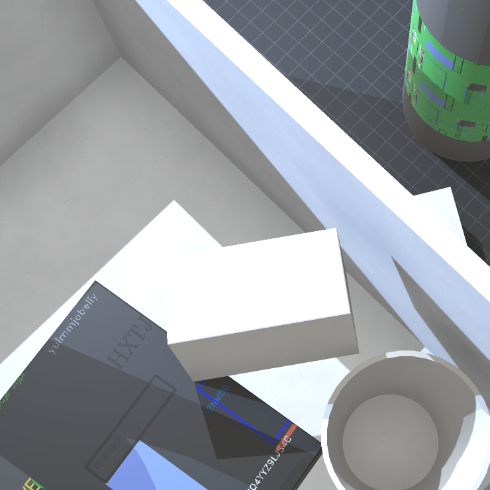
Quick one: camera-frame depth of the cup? 63.1 cm
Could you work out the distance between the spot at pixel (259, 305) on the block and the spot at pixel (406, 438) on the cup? 16 cm
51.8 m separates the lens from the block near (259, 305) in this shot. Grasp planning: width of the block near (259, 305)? 9.1 cm
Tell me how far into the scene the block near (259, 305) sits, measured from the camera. That 51.8 m doesn't fit this picture. I'd estimate 51.8 cm.
